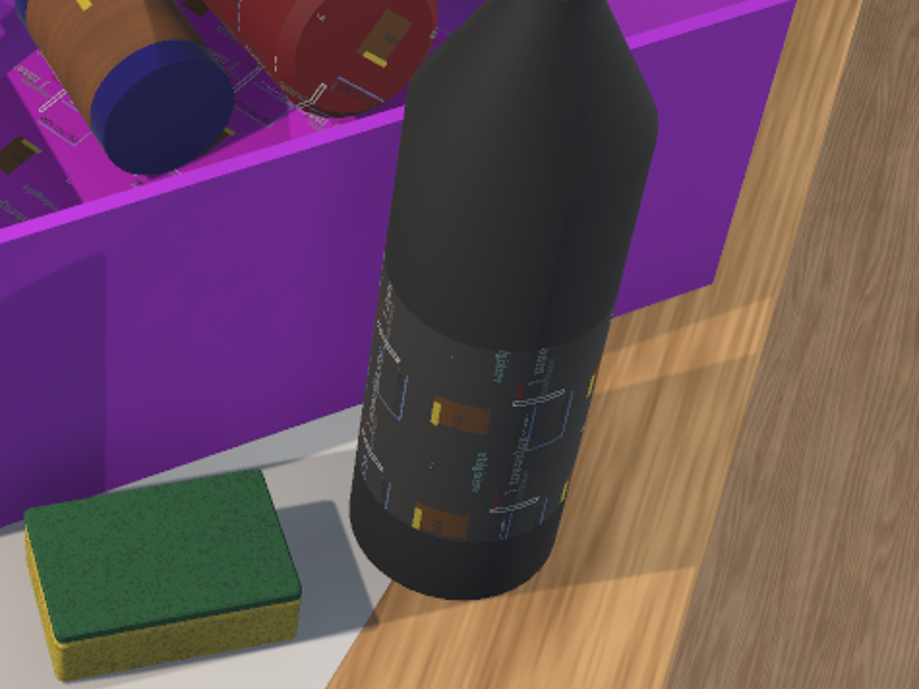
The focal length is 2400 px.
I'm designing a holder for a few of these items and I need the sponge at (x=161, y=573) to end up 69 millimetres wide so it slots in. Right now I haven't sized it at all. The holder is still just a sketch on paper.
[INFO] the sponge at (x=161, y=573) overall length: 104 millimetres.
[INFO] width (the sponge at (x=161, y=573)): 71 millimetres.
